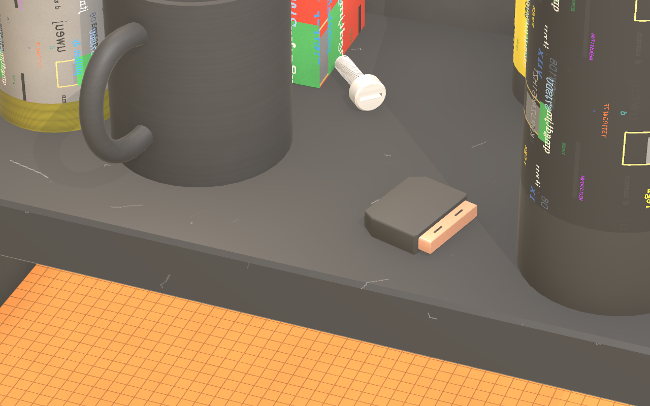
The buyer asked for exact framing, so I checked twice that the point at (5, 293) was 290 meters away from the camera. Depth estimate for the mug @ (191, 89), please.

0.949 meters

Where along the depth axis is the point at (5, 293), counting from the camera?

I think there's been a mix-up: it looks like 2.119 meters, not 290 meters.

